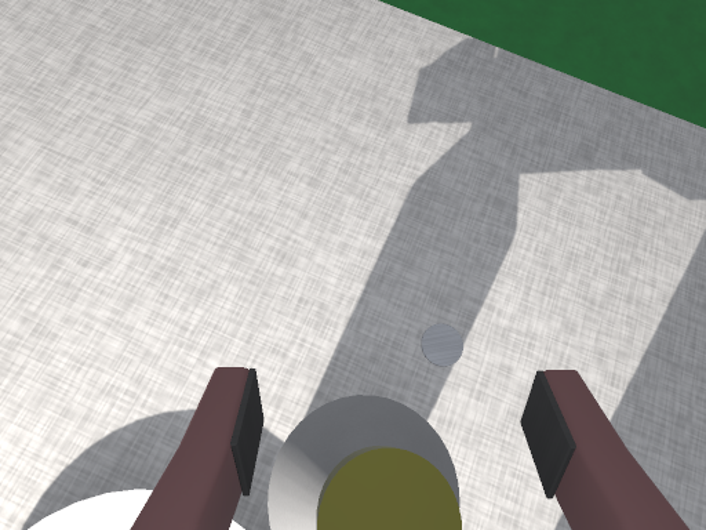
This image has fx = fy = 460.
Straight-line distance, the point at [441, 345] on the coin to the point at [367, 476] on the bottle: 173 millimetres.
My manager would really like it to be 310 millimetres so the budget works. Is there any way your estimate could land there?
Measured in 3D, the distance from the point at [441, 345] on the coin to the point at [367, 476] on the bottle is 173 millimetres.
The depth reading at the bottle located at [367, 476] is 96 millimetres.
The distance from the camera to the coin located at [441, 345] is 262 millimetres.
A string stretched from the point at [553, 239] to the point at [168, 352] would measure 242 millimetres.
